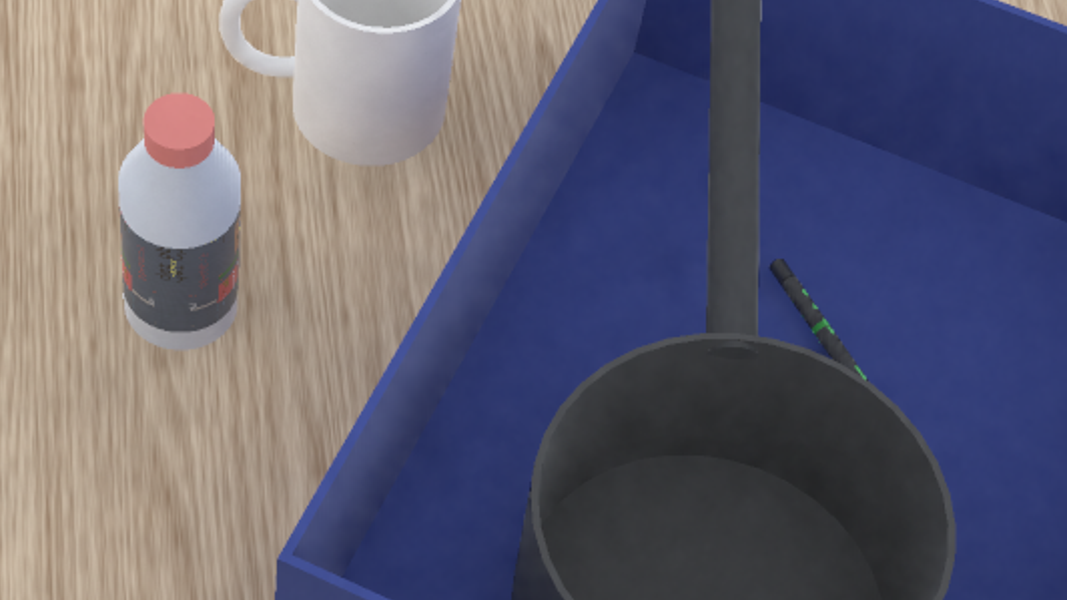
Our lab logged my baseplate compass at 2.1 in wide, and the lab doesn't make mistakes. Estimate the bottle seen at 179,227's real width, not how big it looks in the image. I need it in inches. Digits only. 2
